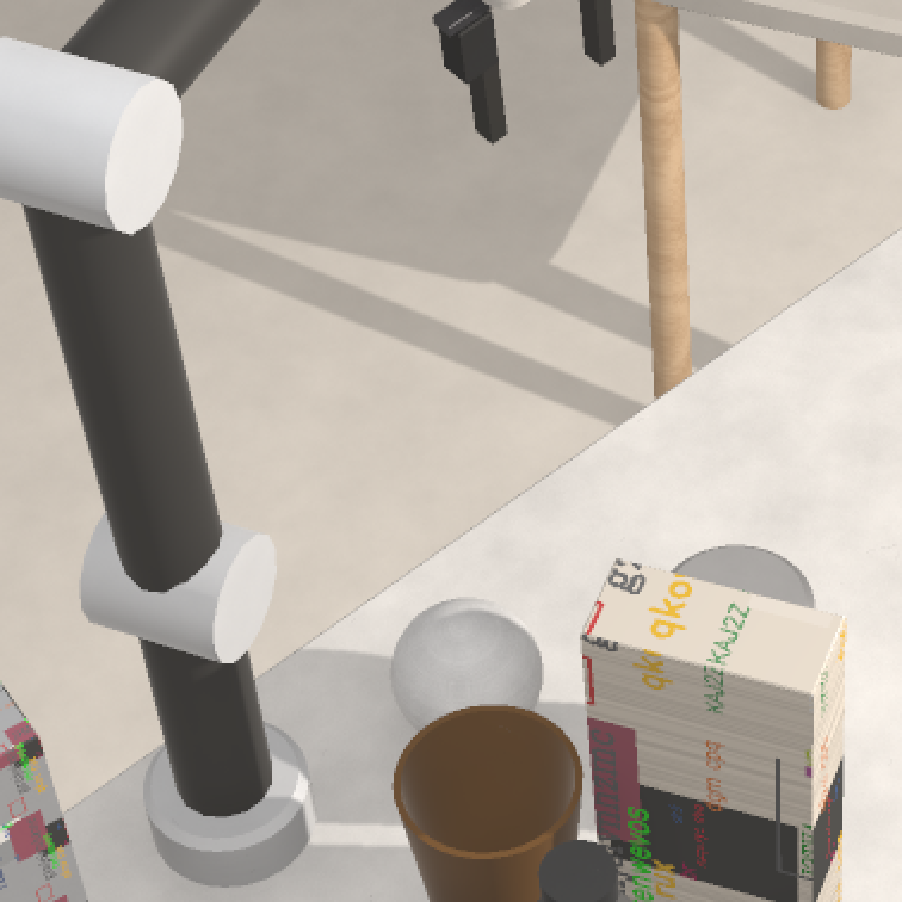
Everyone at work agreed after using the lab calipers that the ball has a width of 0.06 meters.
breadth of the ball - 0.06 meters
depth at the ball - 1.39 meters
